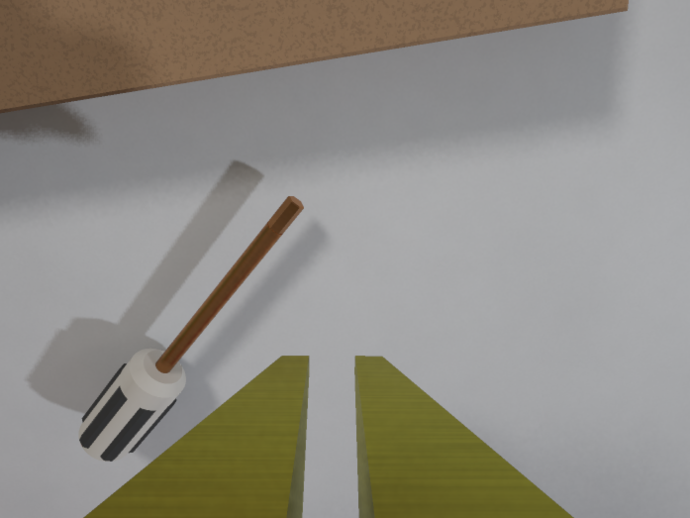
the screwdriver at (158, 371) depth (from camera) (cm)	15
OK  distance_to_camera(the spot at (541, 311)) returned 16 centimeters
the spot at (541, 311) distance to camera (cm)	16
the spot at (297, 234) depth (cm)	14.8
